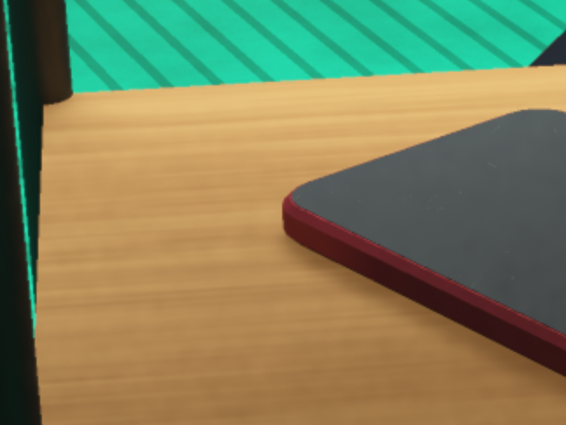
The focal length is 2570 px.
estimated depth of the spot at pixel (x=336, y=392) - 45.9 centimeters.
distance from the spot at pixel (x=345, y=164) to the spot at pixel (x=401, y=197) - 4 centimeters.
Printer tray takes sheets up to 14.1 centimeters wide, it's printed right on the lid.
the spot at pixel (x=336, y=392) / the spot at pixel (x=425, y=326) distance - 3 centimeters.
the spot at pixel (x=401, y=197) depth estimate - 51.6 centimeters.
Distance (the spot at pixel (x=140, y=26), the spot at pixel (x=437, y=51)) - 14.4 centimeters.
